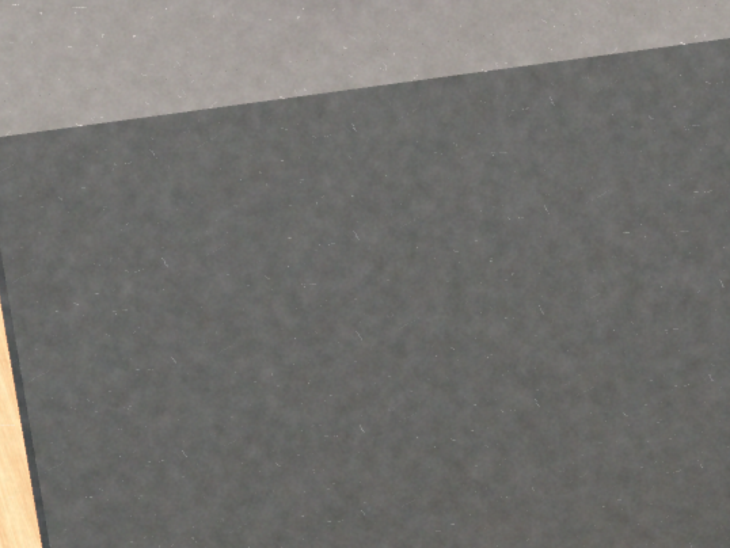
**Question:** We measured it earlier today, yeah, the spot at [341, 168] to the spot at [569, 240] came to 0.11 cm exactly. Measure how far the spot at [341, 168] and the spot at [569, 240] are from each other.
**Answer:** It looks closer to 0.11 m, so I'd double-check that 0.11 cm.

